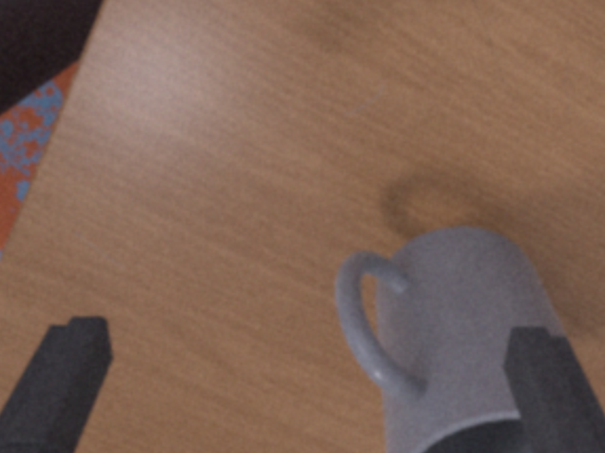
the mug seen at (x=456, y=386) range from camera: 21.4 cm
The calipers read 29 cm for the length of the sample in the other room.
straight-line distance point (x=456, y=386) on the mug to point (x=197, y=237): 14.5 cm
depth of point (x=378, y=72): 25.9 cm
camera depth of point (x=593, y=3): 23.9 cm
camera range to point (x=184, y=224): 30.2 cm
